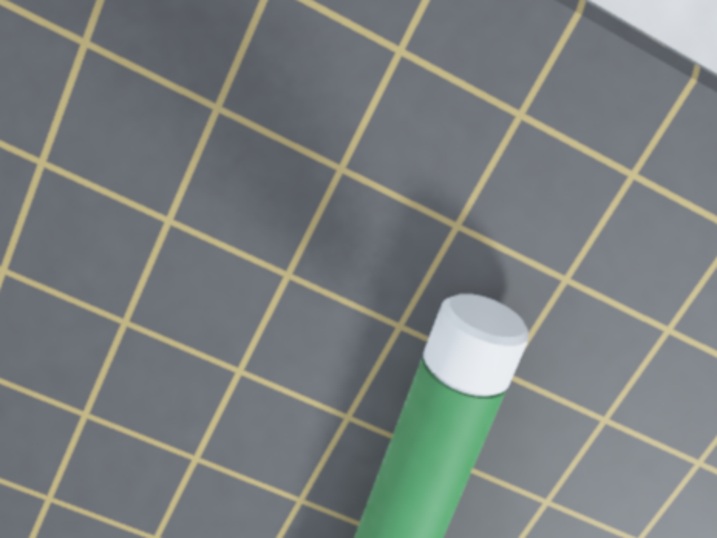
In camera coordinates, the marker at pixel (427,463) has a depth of 13.9 centimetres.
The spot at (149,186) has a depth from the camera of 14 centimetres.
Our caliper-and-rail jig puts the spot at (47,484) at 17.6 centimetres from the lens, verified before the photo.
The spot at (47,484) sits 17.6 centimetres from the camera.
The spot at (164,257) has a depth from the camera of 15.4 centimetres.
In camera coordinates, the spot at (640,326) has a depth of 15.1 centimetres.
